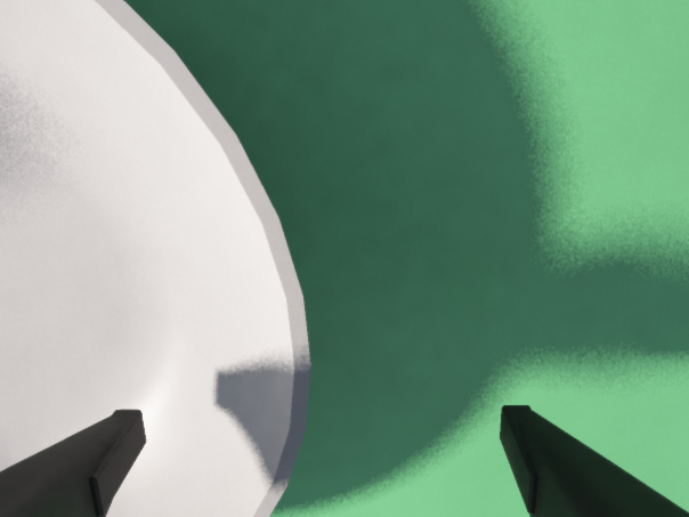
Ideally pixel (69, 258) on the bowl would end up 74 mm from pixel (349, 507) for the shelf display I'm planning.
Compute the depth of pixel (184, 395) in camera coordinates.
approximately 136 mm
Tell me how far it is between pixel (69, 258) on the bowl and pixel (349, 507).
approximately 102 mm
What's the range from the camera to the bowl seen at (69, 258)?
approximately 130 mm
